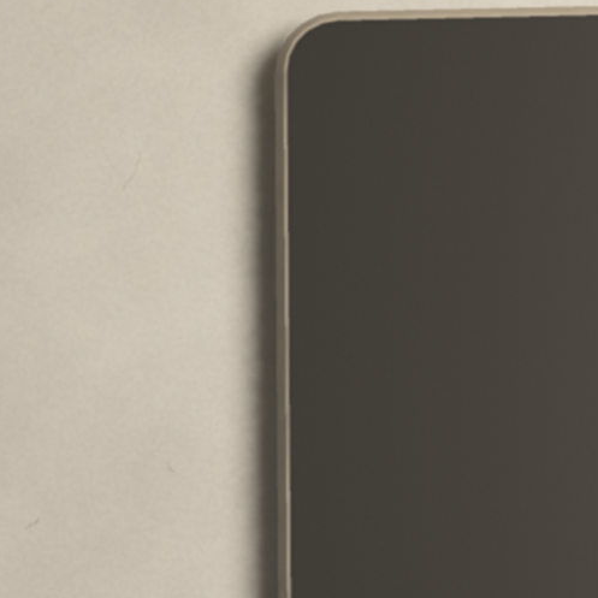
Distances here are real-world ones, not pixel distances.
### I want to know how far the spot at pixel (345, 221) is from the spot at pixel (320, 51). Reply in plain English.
A string stretched from the spot at pixel (345, 221) to the spot at pixel (320, 51) would measure 0.029 meters.

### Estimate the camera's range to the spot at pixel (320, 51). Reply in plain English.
The depth of the spot at pixel (320, 51) is 0.842 meters.

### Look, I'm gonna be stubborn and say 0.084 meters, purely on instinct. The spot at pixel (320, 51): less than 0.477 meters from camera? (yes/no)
no

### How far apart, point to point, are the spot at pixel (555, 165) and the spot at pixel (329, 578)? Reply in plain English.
From the spot at pixel (555, 165) to the spot at pixel (329, 578) it is 0.076 meters.

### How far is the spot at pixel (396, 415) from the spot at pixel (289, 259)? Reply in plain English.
The vector from the spot at pixel (396, 415) to the spot at pixel (289, 259) has a length of 0.031 meters.

